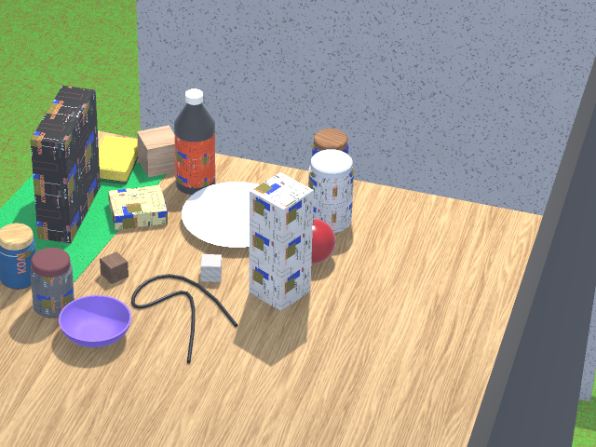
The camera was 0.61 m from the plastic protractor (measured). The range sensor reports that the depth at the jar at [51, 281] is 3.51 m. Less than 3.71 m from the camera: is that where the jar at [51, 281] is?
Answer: yes
